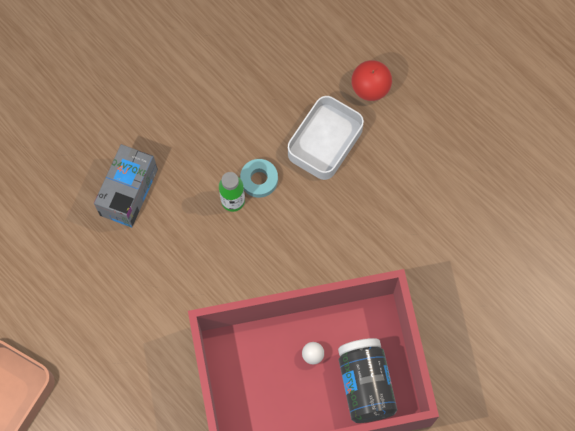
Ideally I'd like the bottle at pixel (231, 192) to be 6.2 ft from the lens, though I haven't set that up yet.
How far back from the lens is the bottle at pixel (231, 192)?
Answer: About 7.1 ft from the camera.
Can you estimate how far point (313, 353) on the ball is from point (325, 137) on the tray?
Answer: Somewhere around 1.4 ft.
